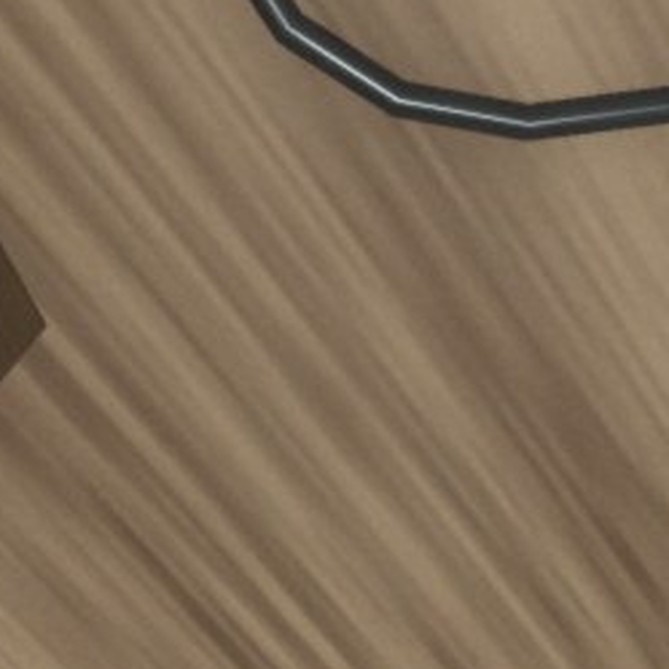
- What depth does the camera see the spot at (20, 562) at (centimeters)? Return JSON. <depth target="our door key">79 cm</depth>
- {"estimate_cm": 14.8}
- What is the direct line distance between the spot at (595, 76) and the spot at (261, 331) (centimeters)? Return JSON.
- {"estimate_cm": 4.7}
